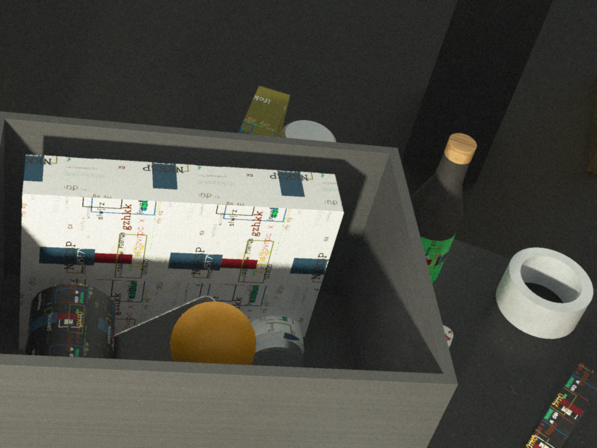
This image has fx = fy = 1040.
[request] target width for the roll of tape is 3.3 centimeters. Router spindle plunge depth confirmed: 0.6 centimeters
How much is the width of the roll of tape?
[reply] For the roll of tape, the width is 10 centimeters.
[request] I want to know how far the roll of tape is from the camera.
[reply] The distance between the lens and the roll of tape is 127.6 centimeters.
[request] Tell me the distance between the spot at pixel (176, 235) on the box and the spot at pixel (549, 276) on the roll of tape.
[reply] Going straight from the spot at pixel (176, 235) on the box to the spot at pixel (549, 276) on the roll of tape covers 52.5 centimeters.
